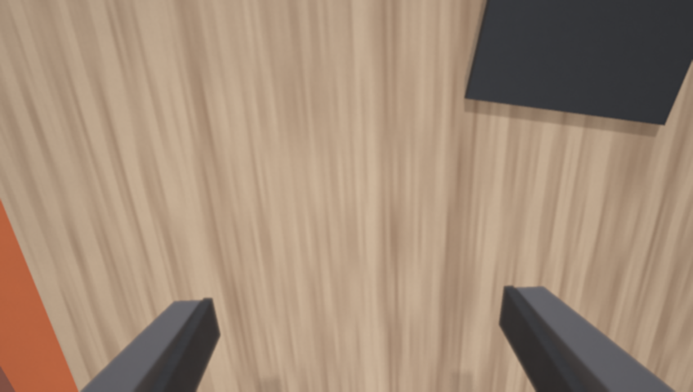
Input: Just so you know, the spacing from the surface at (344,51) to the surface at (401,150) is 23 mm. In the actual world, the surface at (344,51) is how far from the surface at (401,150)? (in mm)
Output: 23 millimetres.
